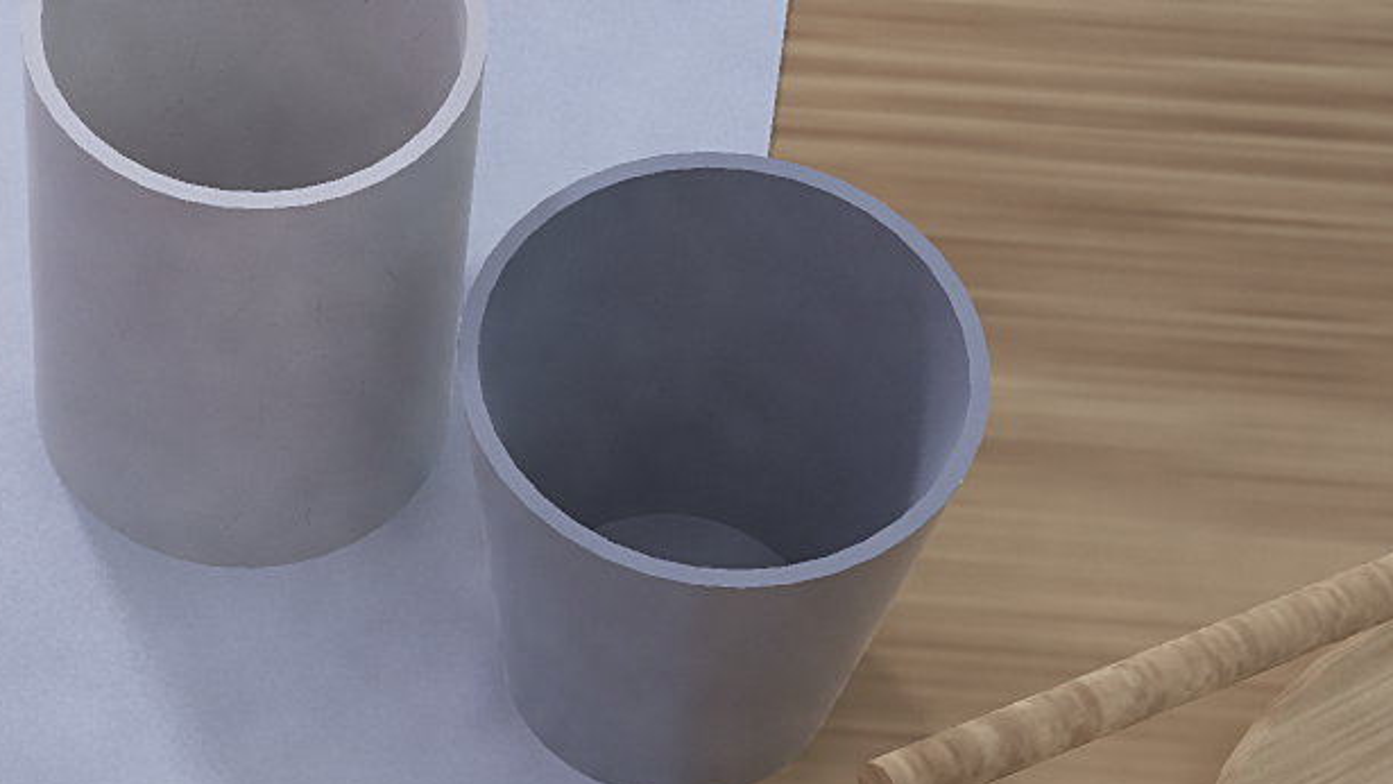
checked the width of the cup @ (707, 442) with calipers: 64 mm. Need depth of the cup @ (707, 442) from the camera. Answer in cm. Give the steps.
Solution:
Physical size ≈ 6.4 cm (given)
Opposite edges: (460, 332), (900, 584)
Apparent size = √((900 - 460)² + (584 - 332)²) = 507 px
Focal length ≈ 4580 px
Distance = focal length × physical size / apparent size = 4580 × 6.4 / 507 = 57.8 cm
